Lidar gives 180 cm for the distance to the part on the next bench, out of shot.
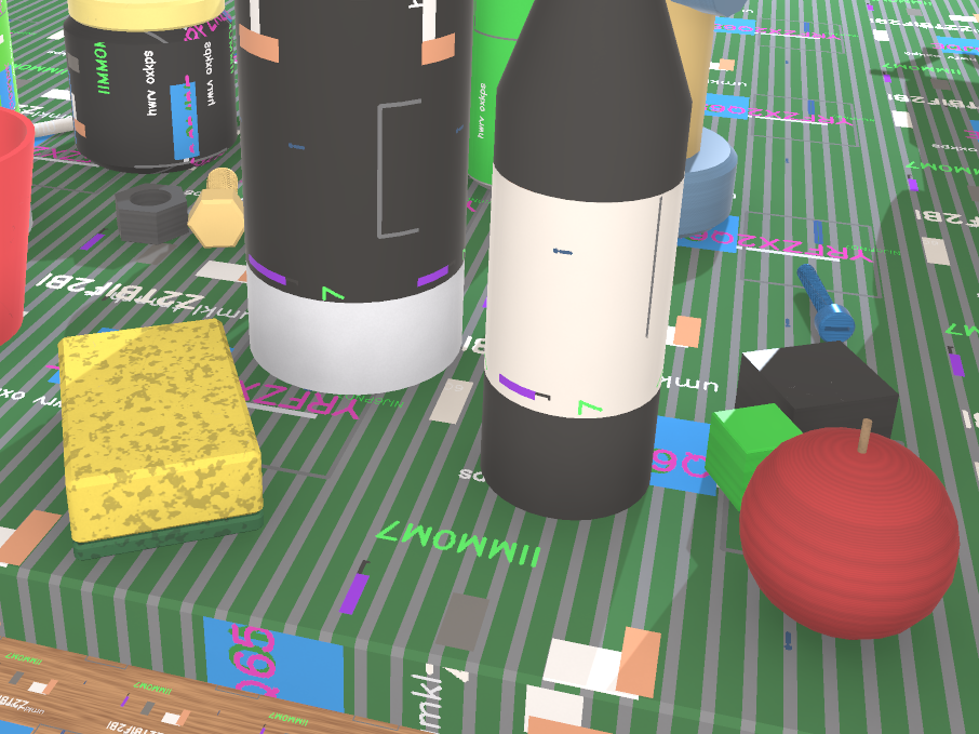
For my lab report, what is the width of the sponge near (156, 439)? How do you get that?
Depth ~ 39.5 cm
Opposite edges: (63, 450), (252, 426)
Size in the image = sqrt((252 - 63)**2 + (450 - 426)**2) = 191 px
Focal length ~ 1240 px
Real size = depth * size in the image / focal length = 39.5 * 191 / 1240 = 6.1 cm
